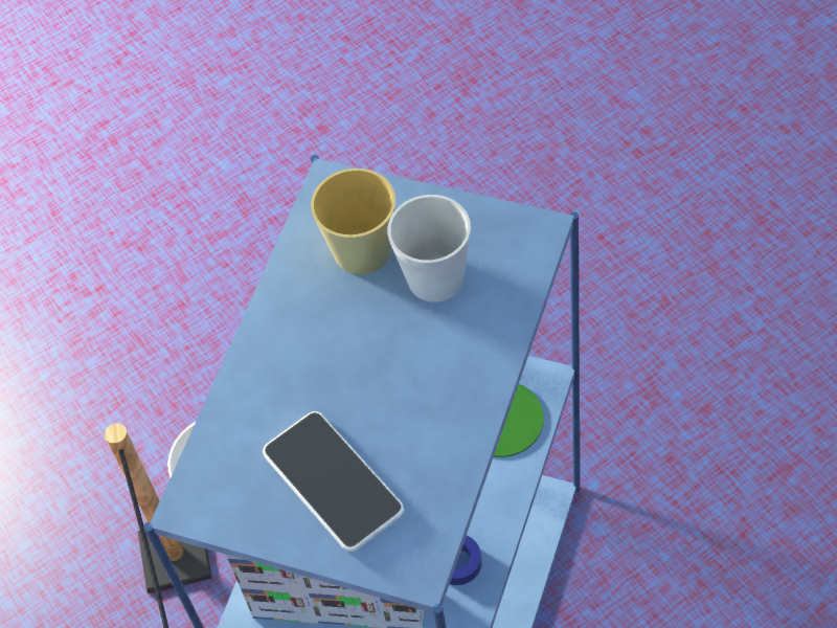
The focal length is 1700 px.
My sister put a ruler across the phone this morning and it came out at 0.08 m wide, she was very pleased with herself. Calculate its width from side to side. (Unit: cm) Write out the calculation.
Real span ≈ 8.0 cm (given)
No estimate is needed, so the answer is 8.0 cm.
